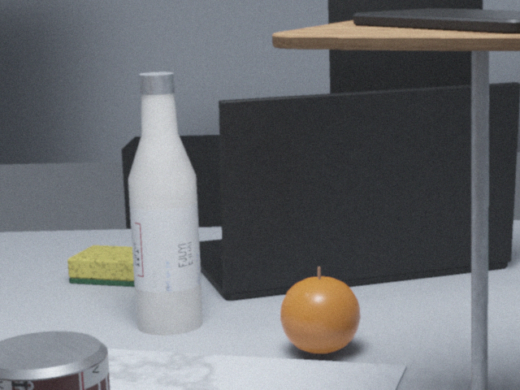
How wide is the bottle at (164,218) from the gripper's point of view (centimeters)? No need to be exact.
About 6cm.

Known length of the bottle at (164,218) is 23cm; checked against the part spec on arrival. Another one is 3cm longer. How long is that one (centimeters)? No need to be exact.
26cm.

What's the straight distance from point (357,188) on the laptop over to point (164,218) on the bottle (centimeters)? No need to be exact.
About 21cm.

